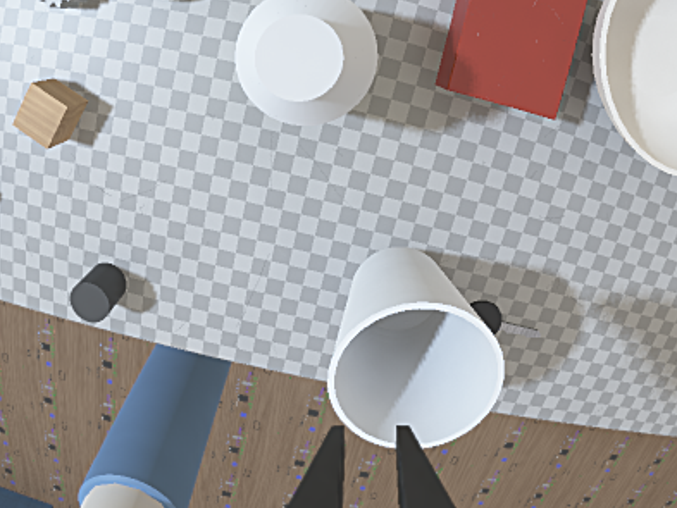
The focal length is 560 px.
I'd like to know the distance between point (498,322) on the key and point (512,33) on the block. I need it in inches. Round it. 7
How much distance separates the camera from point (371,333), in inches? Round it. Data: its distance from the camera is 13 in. 13
